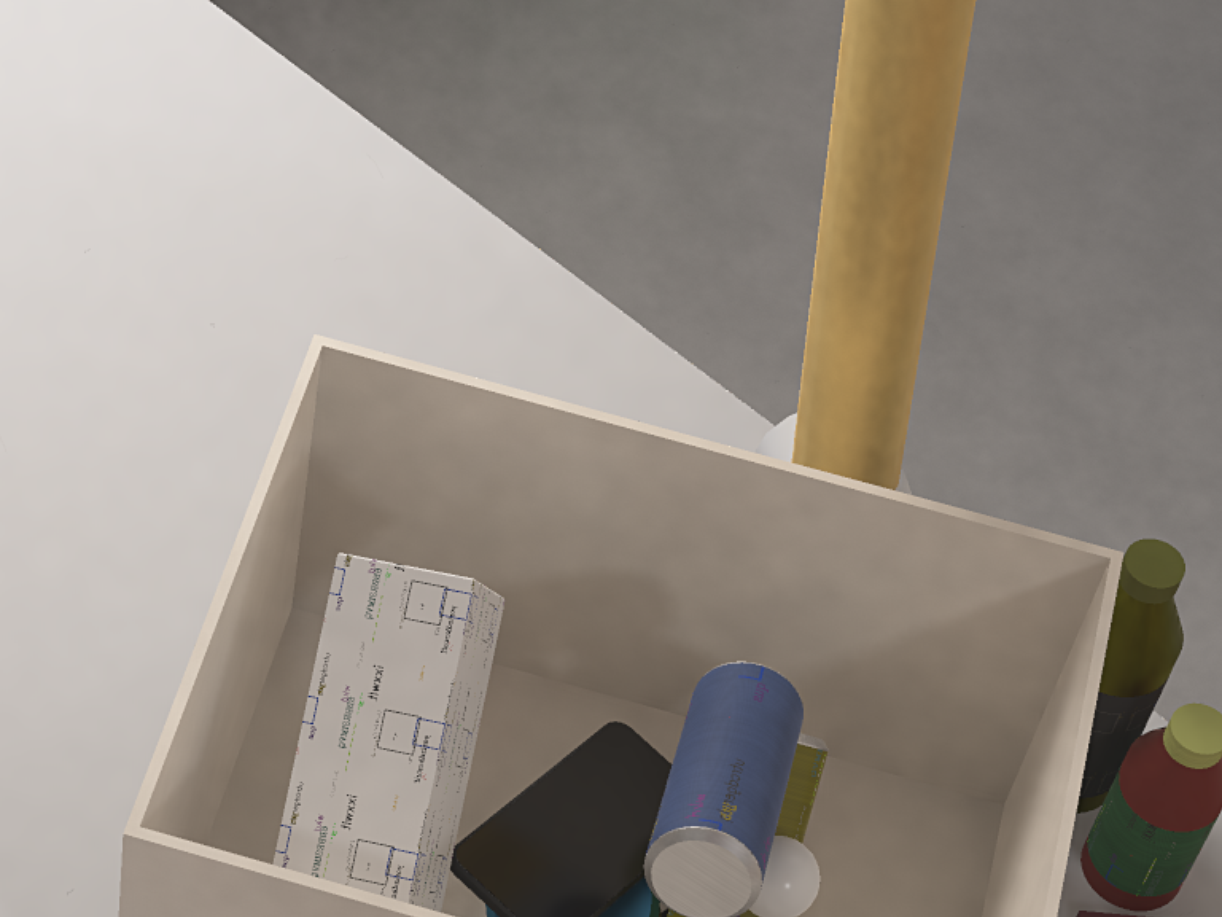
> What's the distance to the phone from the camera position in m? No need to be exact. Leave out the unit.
1.7
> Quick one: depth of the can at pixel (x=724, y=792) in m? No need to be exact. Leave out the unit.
1.6
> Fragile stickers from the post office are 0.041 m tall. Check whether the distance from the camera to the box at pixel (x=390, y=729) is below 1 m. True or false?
false
